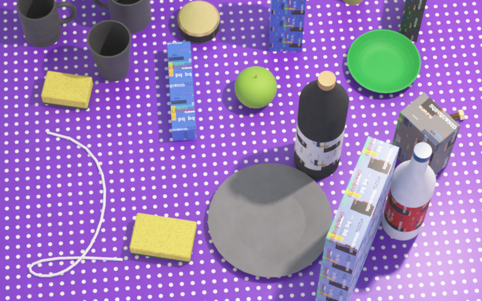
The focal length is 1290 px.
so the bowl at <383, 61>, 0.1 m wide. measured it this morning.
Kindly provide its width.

0.1 m

